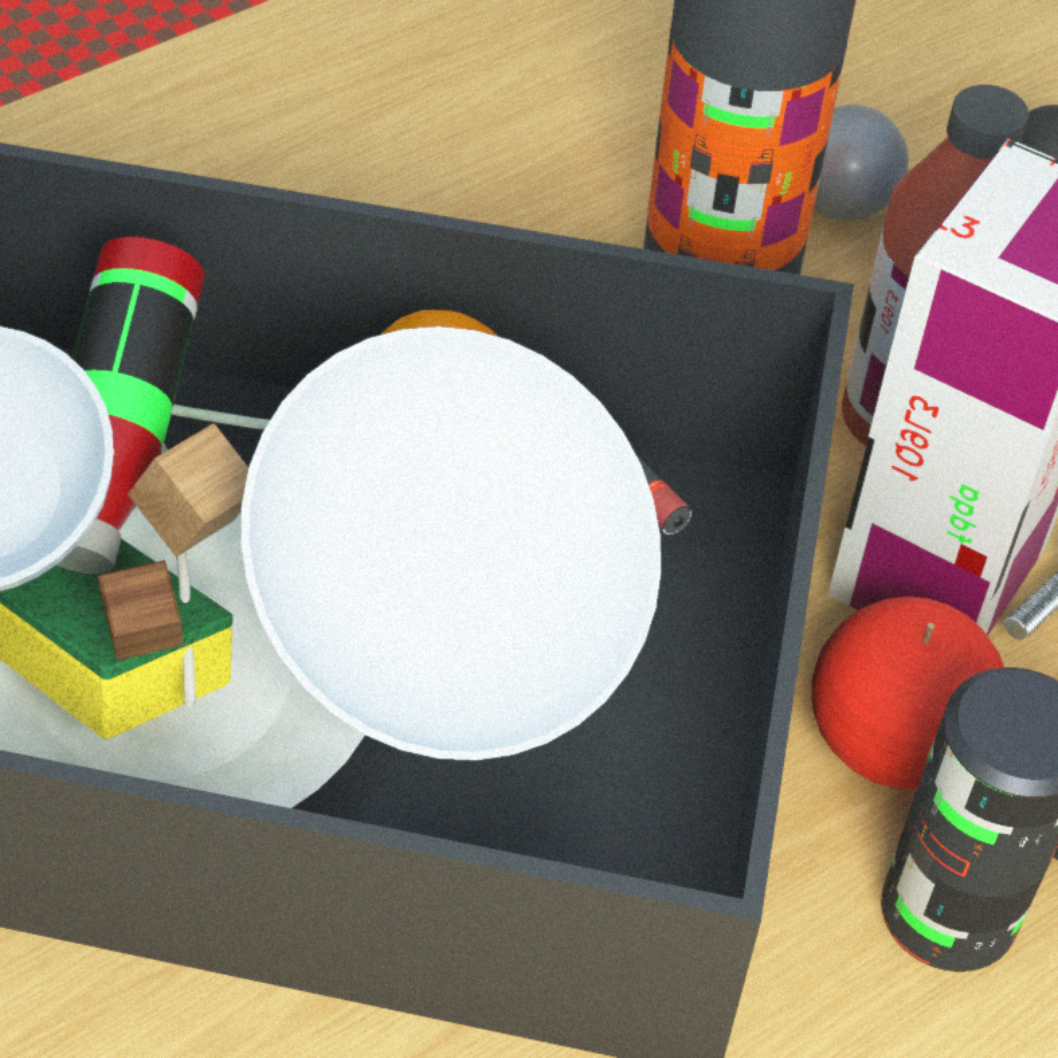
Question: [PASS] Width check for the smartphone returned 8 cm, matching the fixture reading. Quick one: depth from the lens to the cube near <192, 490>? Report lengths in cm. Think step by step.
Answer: Actual size ≈ 4.3 cm
Edges: (151, 522), (238, 455)
Size in the image = √((238 - 151)² + (522 - 455)²) = 110 px
Focal length ≈ 2230 px
Distance = focal length · actual size / size in the image = 2230 · 4.3 / 110 = 87.2 cm
